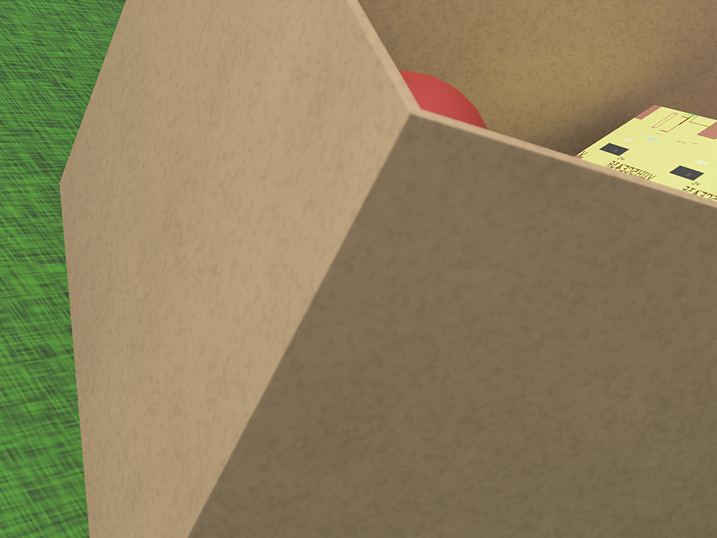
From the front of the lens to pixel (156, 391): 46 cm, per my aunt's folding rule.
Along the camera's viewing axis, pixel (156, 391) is 46 cm out.
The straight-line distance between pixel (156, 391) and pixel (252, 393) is 10.1 cm.
